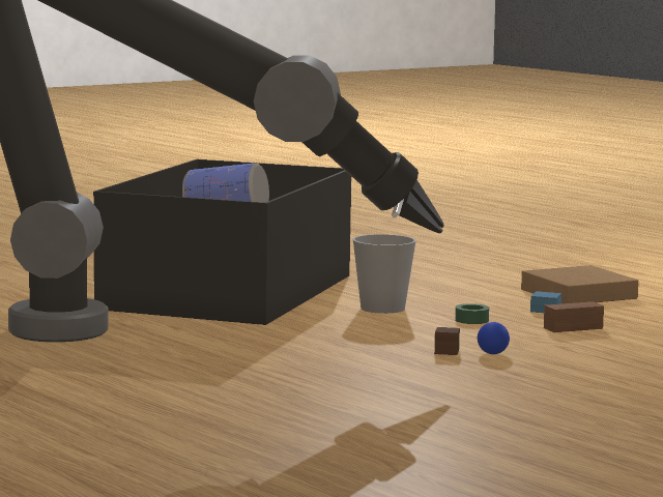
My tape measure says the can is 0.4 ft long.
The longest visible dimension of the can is 0.4 ft.
